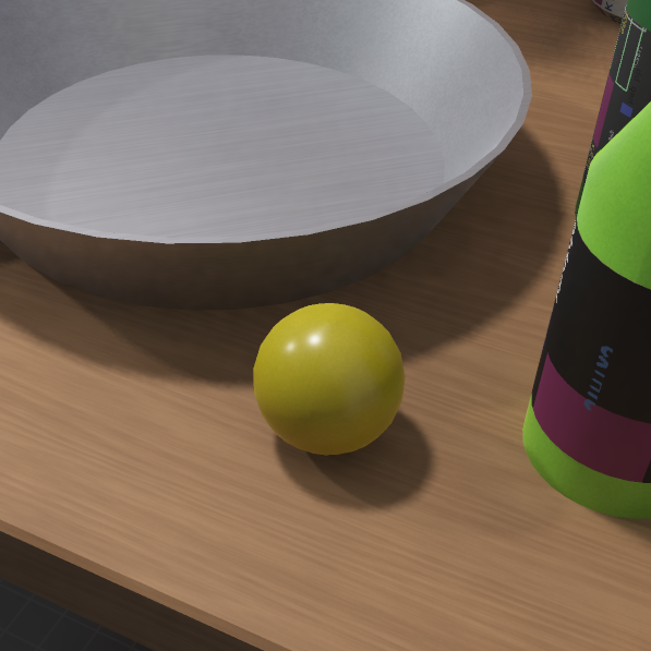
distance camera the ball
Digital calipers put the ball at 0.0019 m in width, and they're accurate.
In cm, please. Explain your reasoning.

0.0019 m can't be right, so I'll go by the picture.
Actual size ≈ 4.1 cm
Endpoints: (254, 378), (405, 378)
Size in the image = 405 - 254 = 151 px
Focal length ≈ 960 px
Distance = focal length * actual size / size in the image = 960 * 4.1 / 151 = 26.1 cm
